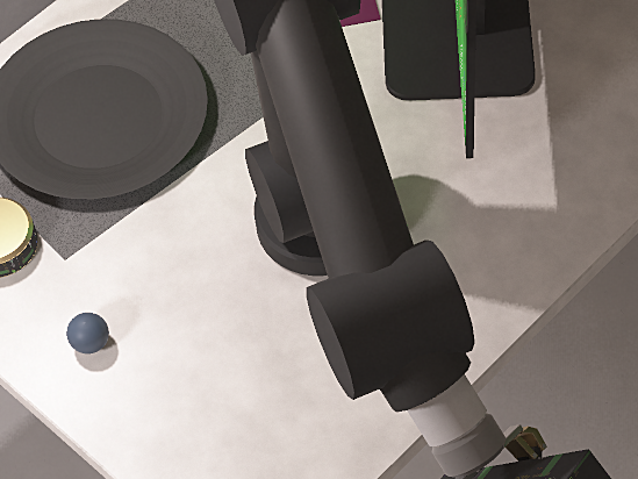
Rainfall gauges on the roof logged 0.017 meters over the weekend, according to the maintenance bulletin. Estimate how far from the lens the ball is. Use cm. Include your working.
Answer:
Actual size ≈ 4.2 cm
Edges: (66, 333), (108, 333)
Size in the image = 108 - 66 = 42 px
Focal length ≈ 1850 px
Distance = focal length * actual size / size in the image = 1850 * 4.2 / 42 = 185.0 cm
